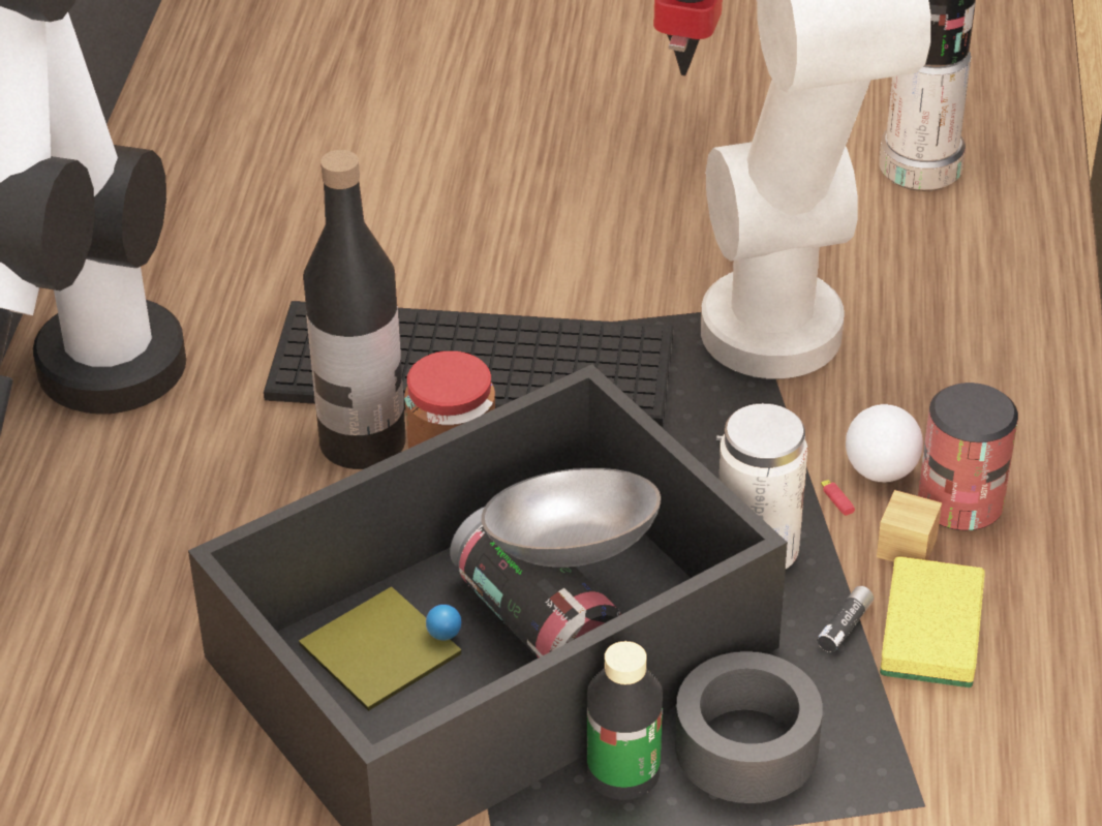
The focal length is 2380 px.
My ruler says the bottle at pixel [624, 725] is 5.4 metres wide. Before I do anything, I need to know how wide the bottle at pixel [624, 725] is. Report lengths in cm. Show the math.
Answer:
5.4 metres can't be right, so I'll go by the picture.
Depth ~ 175.7 cm
Edge pixels: (587, 721), (661, 721)
Size in pixels = 661 - 587 = 74 px
Actual size = depth * size in pixels / focal length = 175.7 * 74 / 2380 = 5.5 cm
